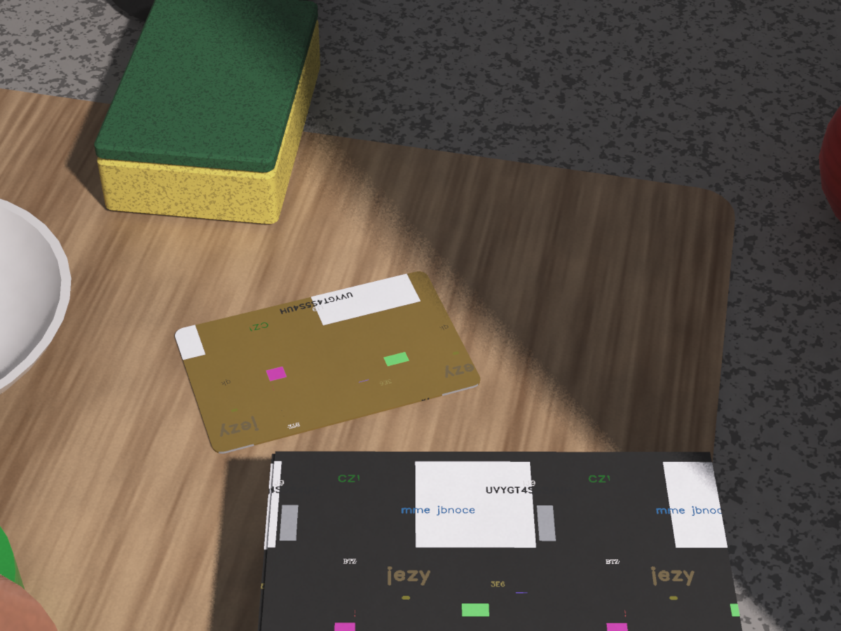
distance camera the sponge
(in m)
Depth: 0.514 metres.
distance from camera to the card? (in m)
0.473 metres.
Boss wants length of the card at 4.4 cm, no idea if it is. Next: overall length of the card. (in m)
Maybe 0.086 metres.
